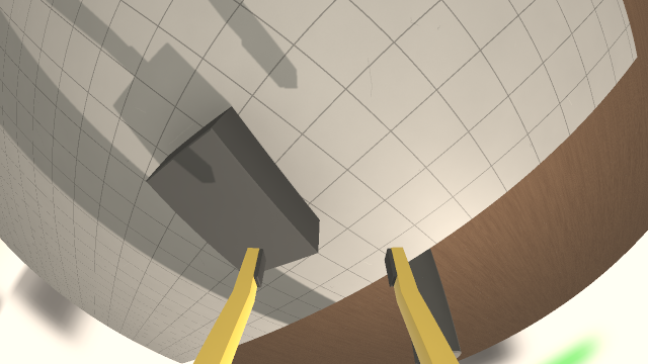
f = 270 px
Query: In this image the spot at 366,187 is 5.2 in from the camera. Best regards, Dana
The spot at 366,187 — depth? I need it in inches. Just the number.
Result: 5.2
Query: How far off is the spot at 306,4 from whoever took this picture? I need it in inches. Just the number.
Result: 3.3
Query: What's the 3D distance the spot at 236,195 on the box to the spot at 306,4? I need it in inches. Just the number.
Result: 3.2
